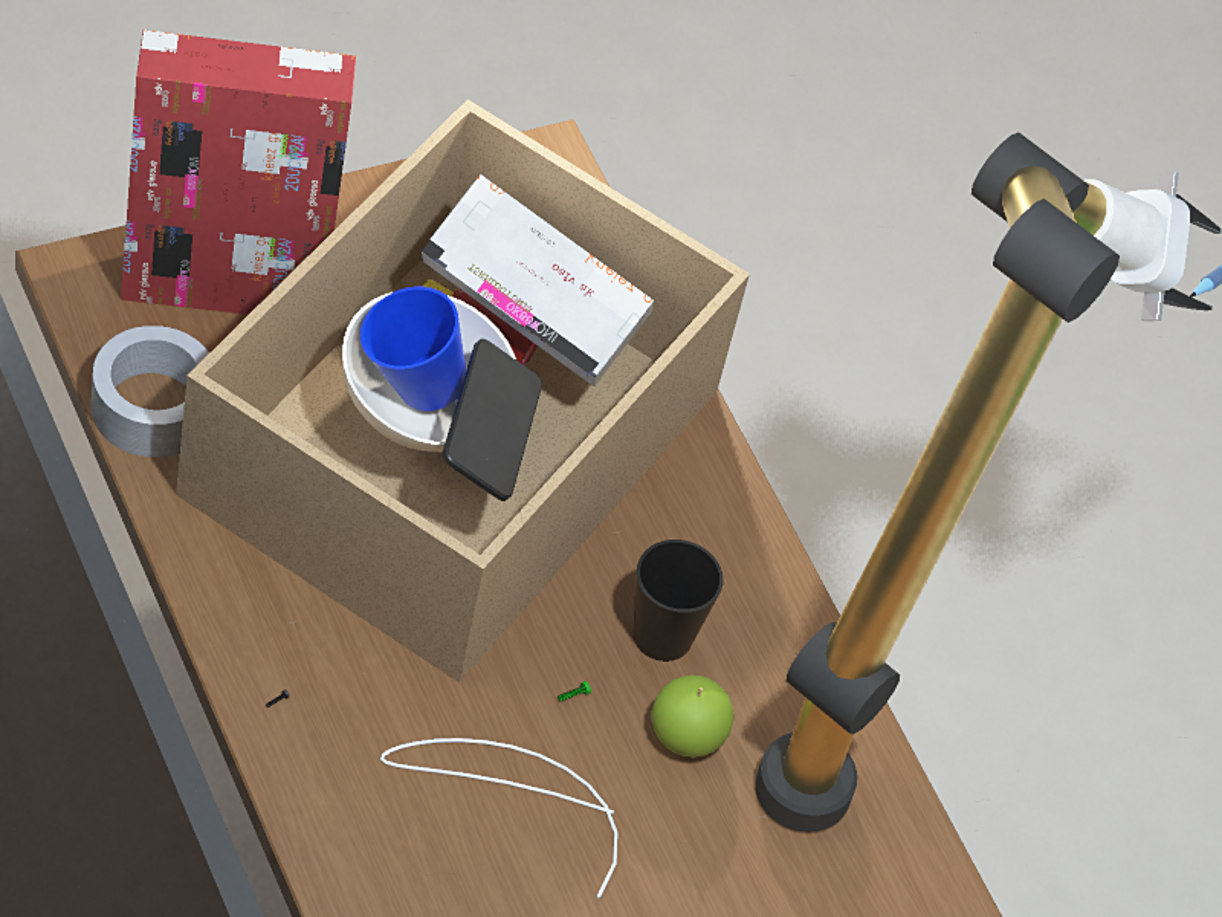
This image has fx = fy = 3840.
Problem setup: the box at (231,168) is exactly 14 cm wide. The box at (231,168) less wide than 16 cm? yes
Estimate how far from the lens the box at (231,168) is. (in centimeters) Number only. 257
